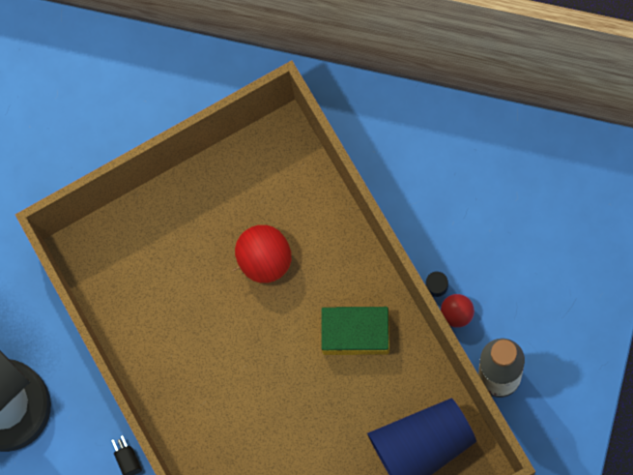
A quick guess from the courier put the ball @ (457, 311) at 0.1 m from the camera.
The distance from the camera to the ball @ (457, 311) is 2.5 m.
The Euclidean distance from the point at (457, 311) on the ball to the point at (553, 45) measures 0.4 m.
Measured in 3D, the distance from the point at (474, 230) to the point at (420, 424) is 0.3 m.
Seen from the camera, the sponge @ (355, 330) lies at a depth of 2.5 m.
